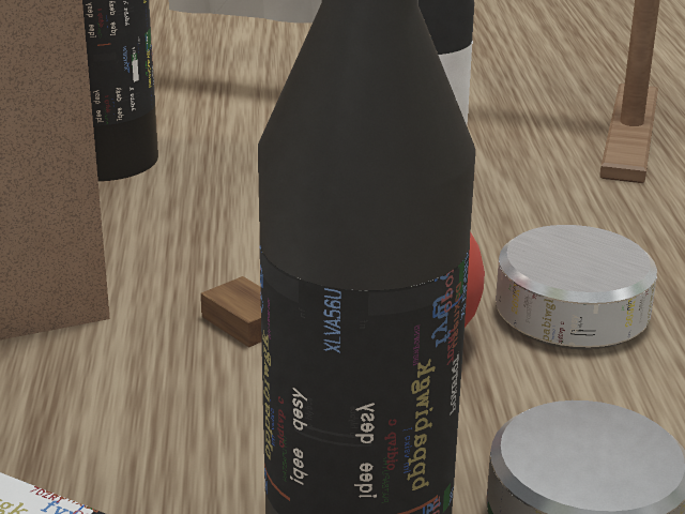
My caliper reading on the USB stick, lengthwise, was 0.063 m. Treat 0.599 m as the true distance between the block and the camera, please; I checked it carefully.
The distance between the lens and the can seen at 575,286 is 0.588 m.
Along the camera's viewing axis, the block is 0.599 m out.
